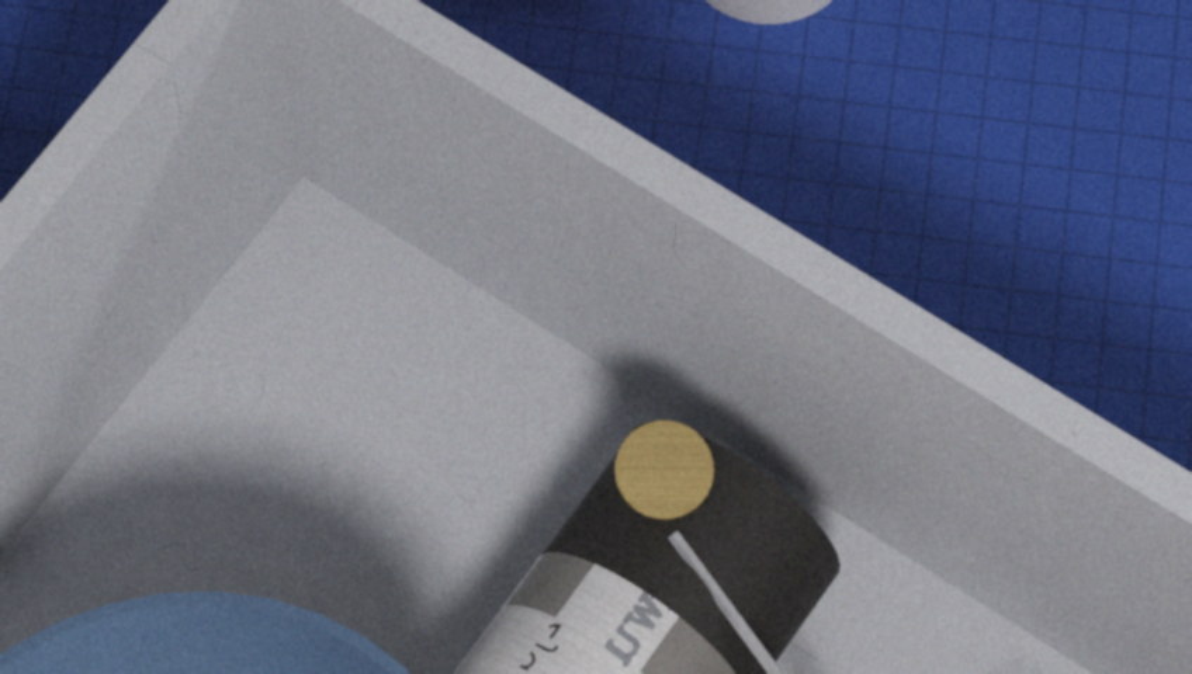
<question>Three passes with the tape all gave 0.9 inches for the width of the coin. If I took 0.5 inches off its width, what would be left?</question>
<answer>That would be 0.4 inches.</answer>
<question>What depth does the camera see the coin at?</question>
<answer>That's 34.6 inches.</answer>
